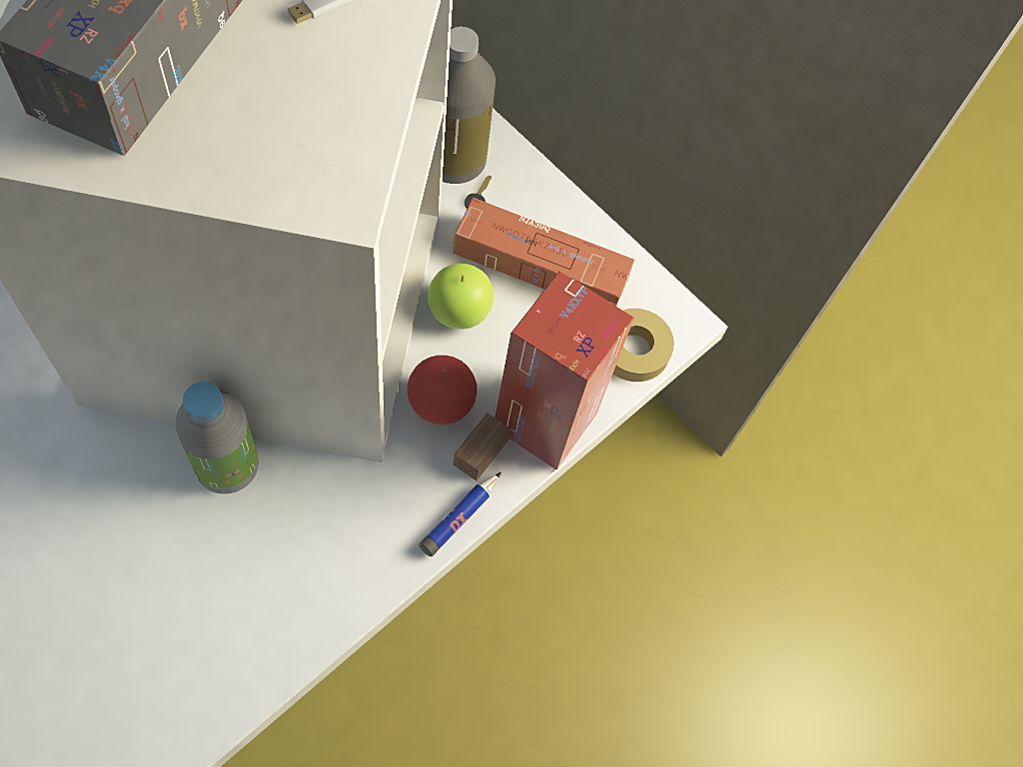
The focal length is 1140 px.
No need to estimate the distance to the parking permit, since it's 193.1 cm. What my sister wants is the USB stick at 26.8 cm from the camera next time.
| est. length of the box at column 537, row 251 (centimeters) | 17.1 |
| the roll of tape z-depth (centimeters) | 109.4 |
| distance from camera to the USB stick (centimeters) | 78 |
